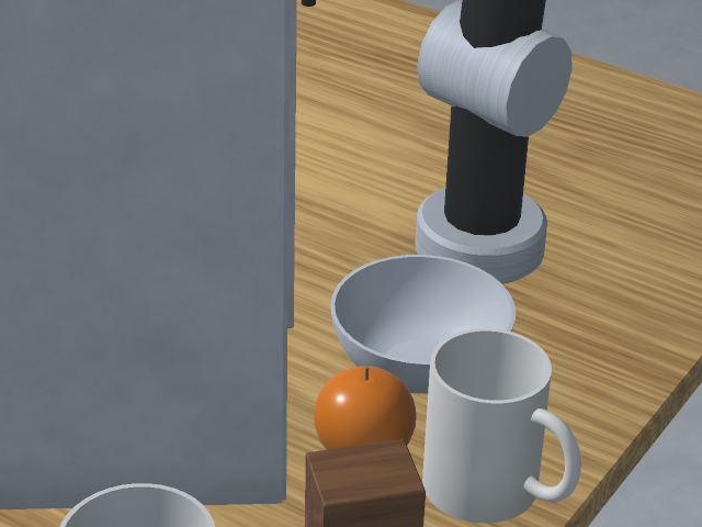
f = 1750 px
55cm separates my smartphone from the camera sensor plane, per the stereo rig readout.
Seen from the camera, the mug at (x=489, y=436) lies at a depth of 109.5cm.
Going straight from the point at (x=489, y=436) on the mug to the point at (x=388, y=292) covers 22.7cm.
